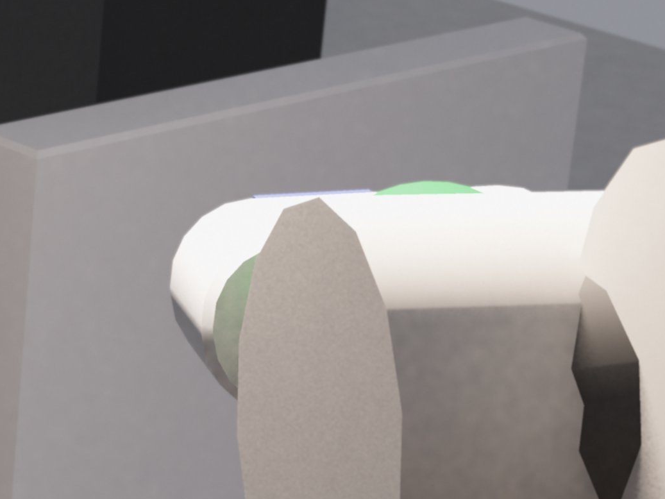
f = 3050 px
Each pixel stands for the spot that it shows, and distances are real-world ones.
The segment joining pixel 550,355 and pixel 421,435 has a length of 3.4 cm.
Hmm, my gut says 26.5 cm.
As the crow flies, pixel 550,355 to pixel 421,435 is 3.4 cm.
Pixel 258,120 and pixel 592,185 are 290.4 cm apart.
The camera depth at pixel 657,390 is 60.7 cm.
